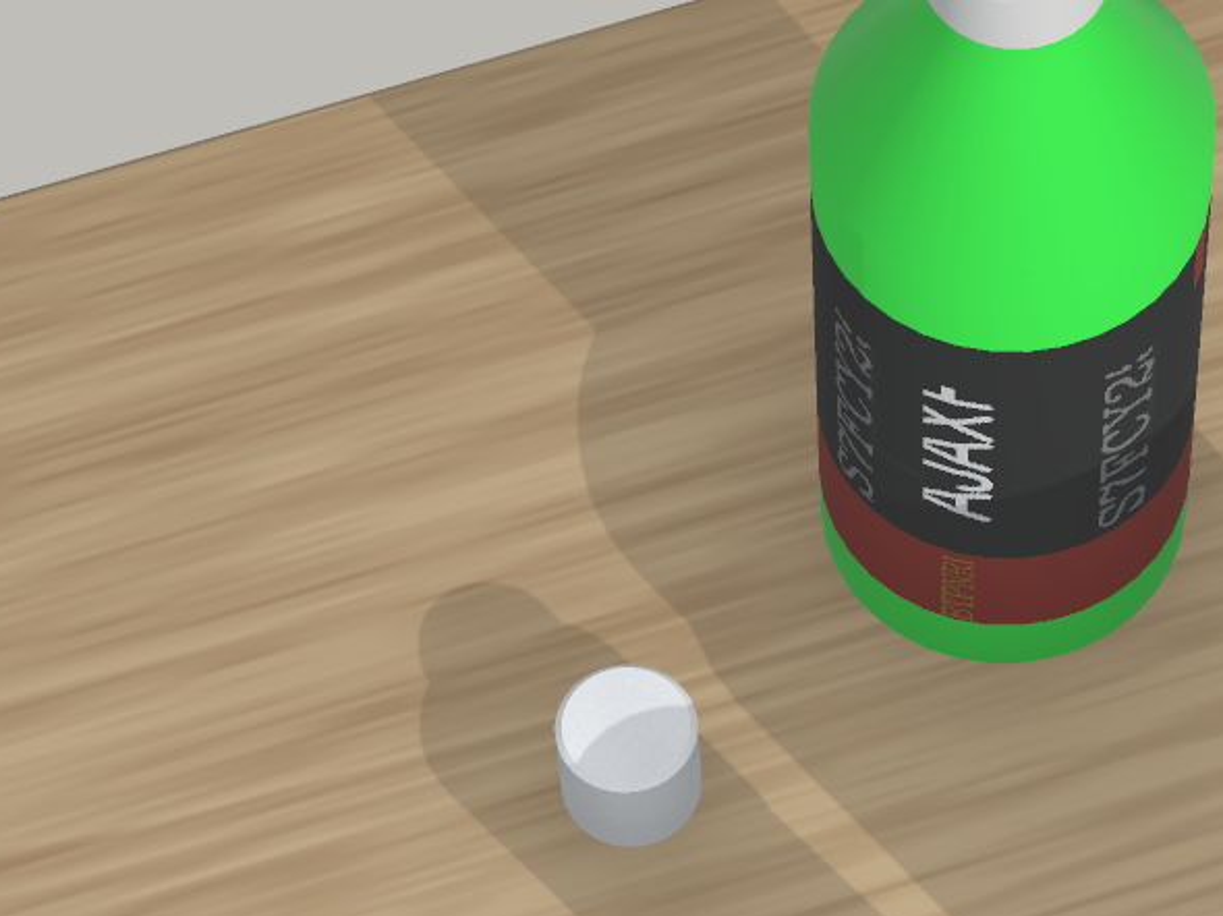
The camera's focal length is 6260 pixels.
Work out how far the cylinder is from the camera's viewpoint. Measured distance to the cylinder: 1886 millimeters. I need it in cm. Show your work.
Distance = 188.6 cm (your figure)
So the depth is 188.6 cm.
